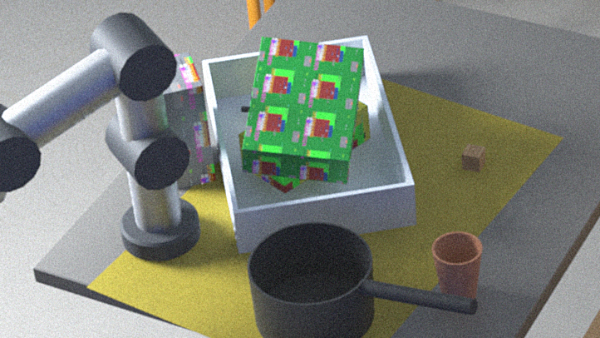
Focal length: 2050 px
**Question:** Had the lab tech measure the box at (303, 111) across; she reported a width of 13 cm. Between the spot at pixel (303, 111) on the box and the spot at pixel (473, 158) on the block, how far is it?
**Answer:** 22 cm

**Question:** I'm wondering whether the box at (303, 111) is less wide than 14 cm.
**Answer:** yep

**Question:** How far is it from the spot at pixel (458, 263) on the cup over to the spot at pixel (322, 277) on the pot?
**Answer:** Straight line: 18 cm.

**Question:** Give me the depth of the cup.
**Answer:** Depth: 232 cm.

